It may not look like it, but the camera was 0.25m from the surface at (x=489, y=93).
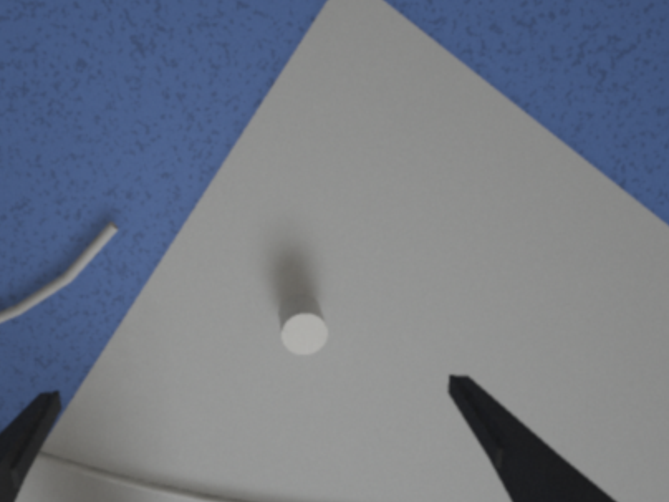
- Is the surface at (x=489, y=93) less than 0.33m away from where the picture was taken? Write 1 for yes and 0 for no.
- 1
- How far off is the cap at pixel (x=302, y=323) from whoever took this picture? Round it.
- It's 0.25m away.
